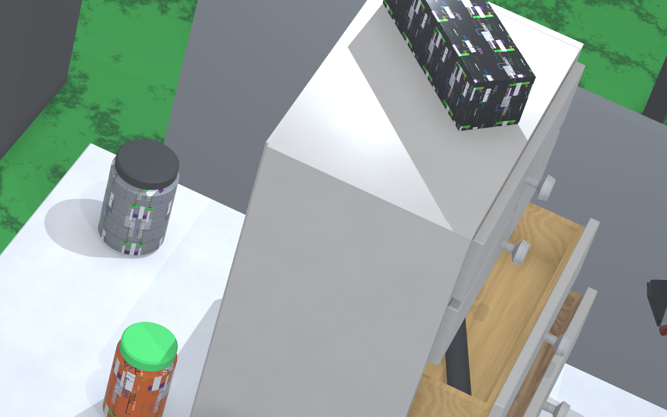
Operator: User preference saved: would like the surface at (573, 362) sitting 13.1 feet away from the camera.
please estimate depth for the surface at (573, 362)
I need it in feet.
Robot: 11.2 feet.
